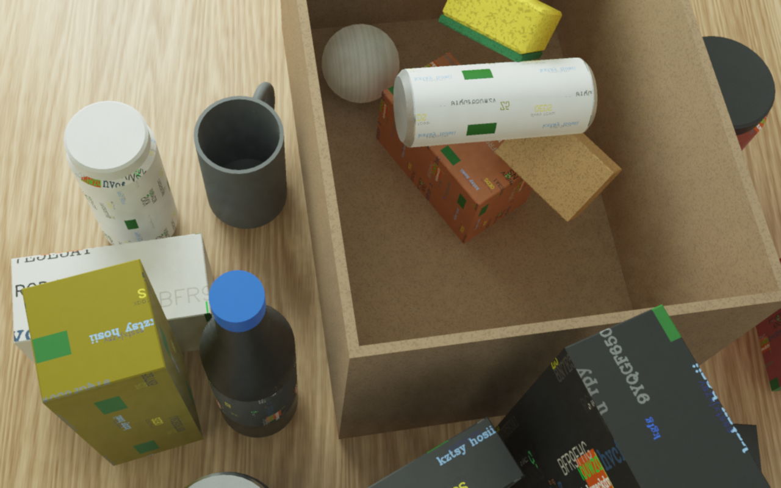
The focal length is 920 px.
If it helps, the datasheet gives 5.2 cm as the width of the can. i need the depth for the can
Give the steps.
Actual span = 5.2 cm (your figure)
Endpoints: (492, 64), (498, 140)
Span in pixels = sqrt((498 - 492)**2 + (140 - 64)**2) = 76 px
Distance from the camera = focal length * actual span / span in pixels = 920 * 5.2 / 76 = 62.9 cm
